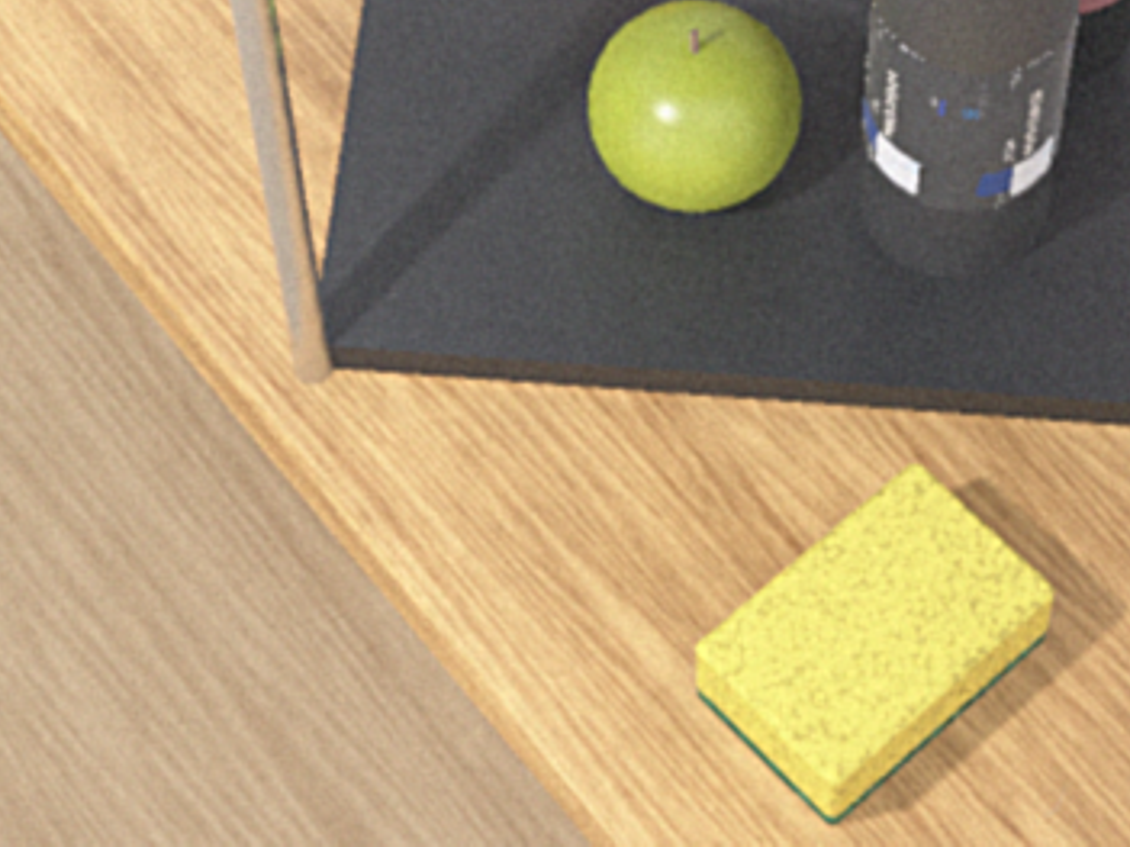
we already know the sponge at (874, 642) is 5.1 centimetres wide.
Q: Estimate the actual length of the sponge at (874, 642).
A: about 7.6 centimetres
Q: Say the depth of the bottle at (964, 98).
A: about 86.7 centimetres
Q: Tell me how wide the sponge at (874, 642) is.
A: 5.1 centimetres
